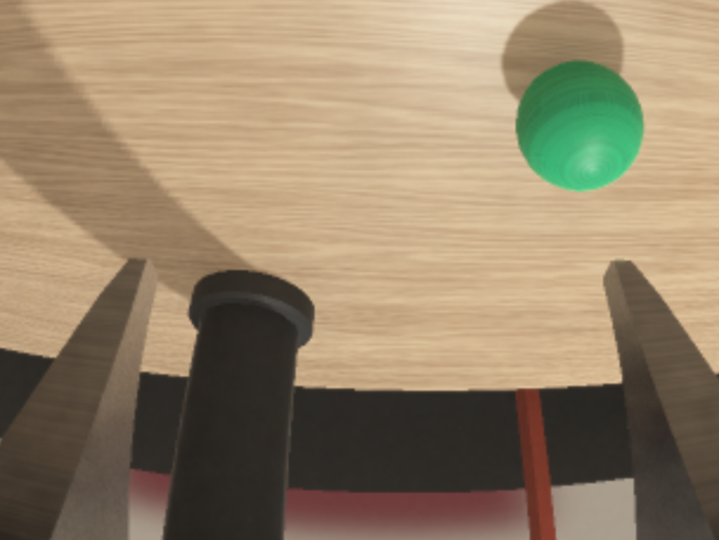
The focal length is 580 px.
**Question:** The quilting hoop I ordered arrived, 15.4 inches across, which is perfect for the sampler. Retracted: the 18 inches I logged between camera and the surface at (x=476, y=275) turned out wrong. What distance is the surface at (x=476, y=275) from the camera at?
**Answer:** The surface at (x=476, y=275) sits about 14.8 inches away.

